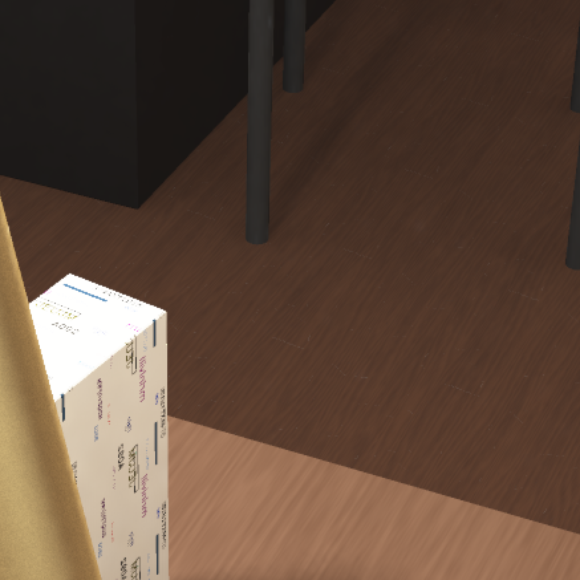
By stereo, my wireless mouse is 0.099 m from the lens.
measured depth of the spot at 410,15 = 3.171 m
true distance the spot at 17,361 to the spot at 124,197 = 2.071 m
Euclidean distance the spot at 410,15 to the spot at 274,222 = 0.591 m
